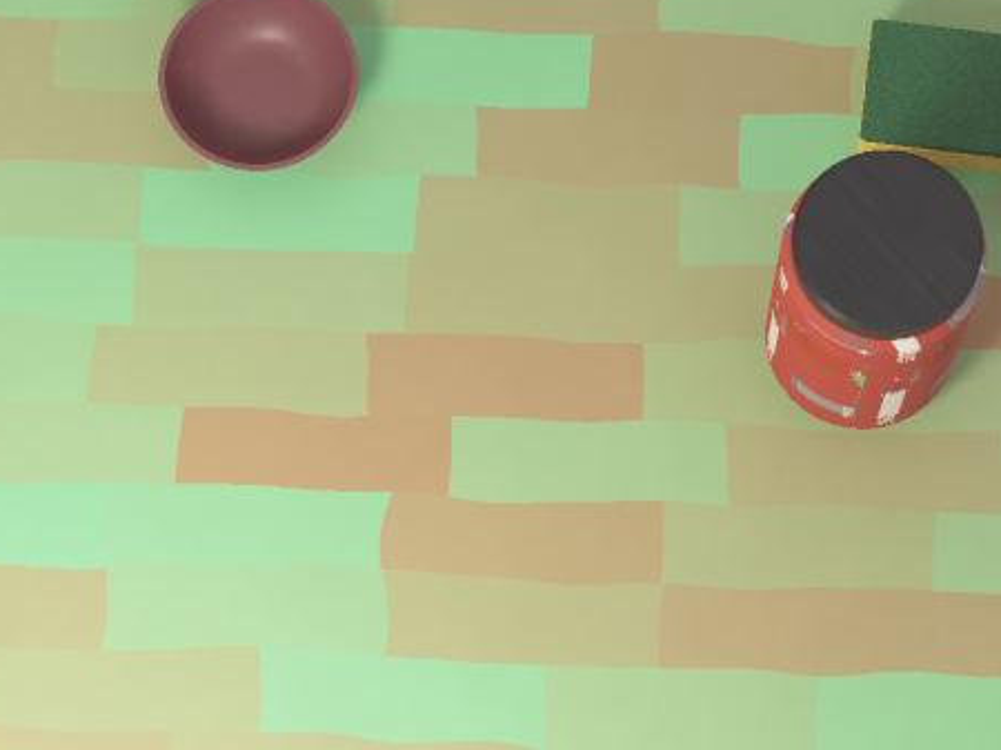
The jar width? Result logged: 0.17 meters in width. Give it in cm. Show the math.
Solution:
Actual span = 17.0 cm, as given
There's nothing to calculate: the width is 17.0 cm.
